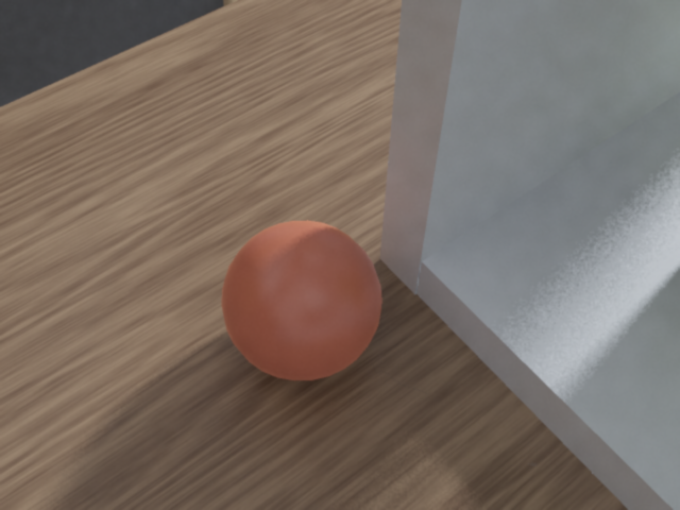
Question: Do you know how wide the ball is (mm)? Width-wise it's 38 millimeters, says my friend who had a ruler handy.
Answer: 38 millimeters.

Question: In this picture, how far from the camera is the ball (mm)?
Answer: Around 175 millimeters.

